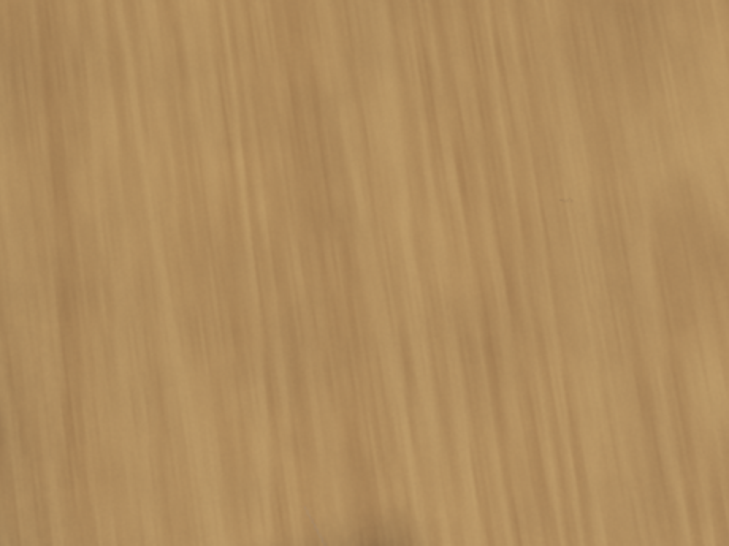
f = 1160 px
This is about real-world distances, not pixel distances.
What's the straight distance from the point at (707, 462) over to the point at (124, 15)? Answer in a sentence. It's about 175 millimeters.
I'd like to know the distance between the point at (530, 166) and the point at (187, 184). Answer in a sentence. I get 82 millimeters.
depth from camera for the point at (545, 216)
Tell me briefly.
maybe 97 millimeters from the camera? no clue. Close to 265 millimeters.
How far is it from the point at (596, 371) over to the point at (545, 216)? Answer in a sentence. They're about 38 millimeters apart.
